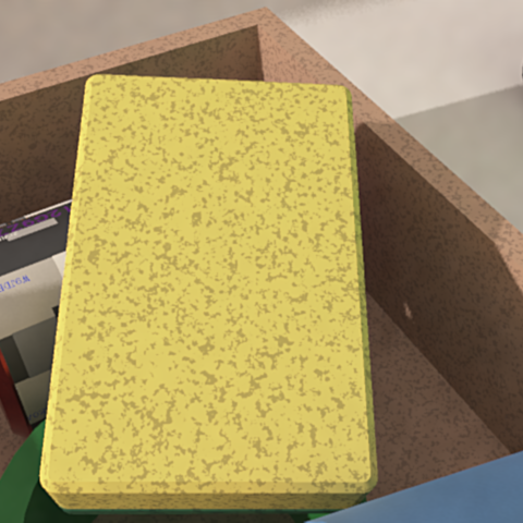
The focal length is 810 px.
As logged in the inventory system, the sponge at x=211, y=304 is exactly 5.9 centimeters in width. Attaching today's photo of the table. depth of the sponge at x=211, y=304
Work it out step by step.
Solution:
Real span ≈ 5.9 cm (your figure)
Edges: (61, 294), (364, 294)
Span in the image = 364 - 61 = 303 px
Distance from the camera = focal length · real span / span in the image = 810 · 5.9 / 303 = 15.8 cm
